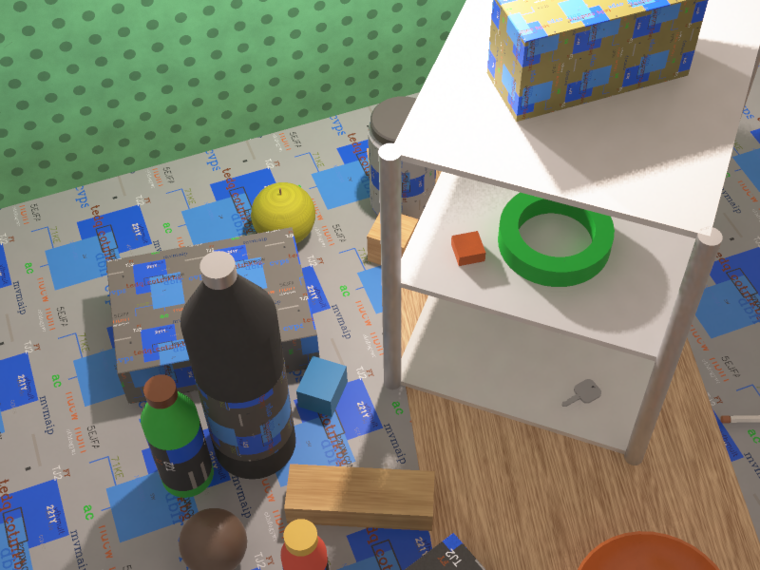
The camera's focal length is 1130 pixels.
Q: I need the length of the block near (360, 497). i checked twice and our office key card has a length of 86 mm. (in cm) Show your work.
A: Depth ≈ 113.3 cm
Edge pixels: (286, 493), (432, 501)
Span in the image = sqrt((432 - 286)^2 + (501 - 493)^2) = 146 px
True span = depth * span in the image / focal length = 113.3 * 146 / 1130 = 14.6 cm
